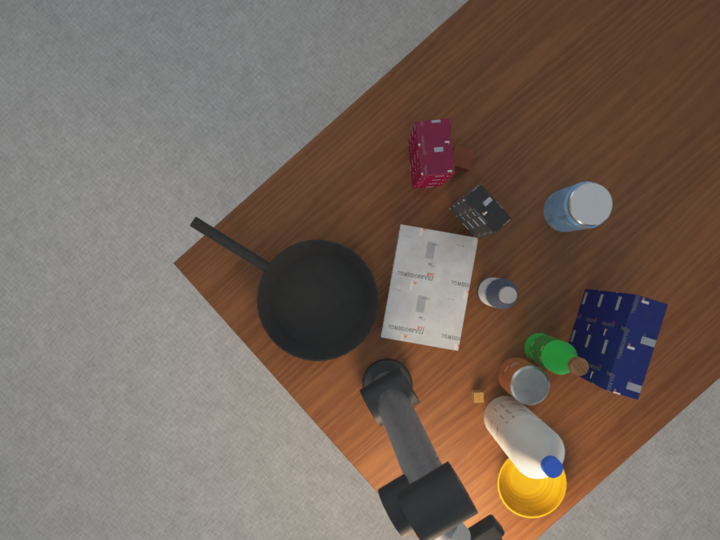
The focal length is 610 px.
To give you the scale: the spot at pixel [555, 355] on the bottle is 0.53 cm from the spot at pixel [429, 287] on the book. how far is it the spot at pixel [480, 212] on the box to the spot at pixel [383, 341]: 34.4 cm
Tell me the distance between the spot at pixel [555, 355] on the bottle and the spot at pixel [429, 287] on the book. It looks closer to 27.6 cm, so I'd double-check that 0.53 cm.
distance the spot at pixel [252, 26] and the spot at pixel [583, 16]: 105.4 cm
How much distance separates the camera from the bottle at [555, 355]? 108.5 cm
